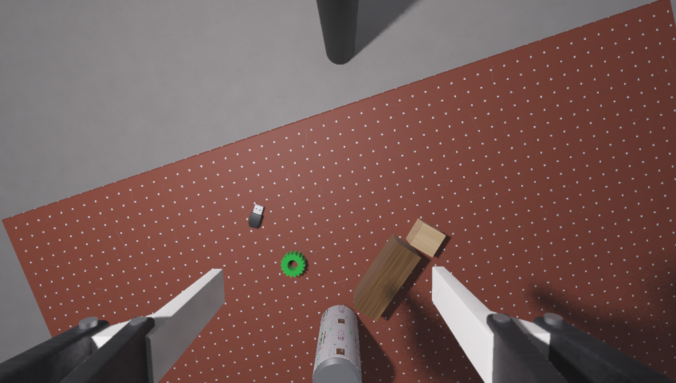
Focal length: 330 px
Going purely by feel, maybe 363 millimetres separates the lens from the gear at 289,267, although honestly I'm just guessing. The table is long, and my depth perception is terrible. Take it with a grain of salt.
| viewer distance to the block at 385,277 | 419 millimetres |
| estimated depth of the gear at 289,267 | 465 millimetres |
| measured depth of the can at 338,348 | 368 millimetres |
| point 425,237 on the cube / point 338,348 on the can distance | 174 millimetres |
